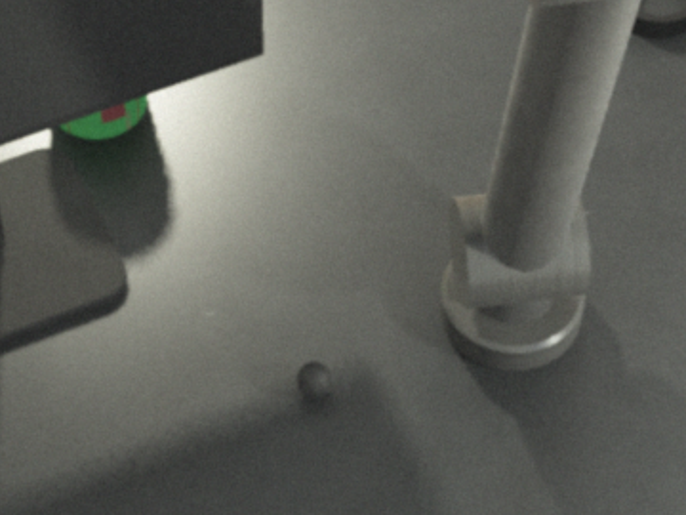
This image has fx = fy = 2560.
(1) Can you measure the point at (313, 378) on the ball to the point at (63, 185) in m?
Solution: 0.3 metres
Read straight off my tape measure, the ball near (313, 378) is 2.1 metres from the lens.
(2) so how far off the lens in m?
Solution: 2.1 metres
